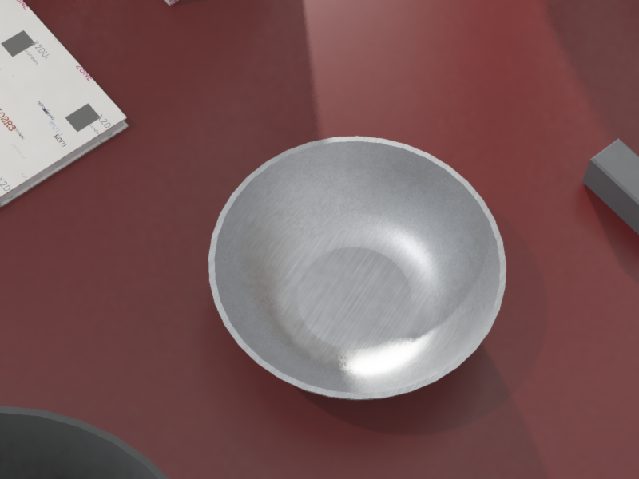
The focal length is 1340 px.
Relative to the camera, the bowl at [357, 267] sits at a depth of 716 millimeters.
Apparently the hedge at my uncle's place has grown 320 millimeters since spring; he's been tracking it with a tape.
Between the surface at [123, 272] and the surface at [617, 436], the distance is 272 millimeters.
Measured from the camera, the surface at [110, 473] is 587 millimeters away.
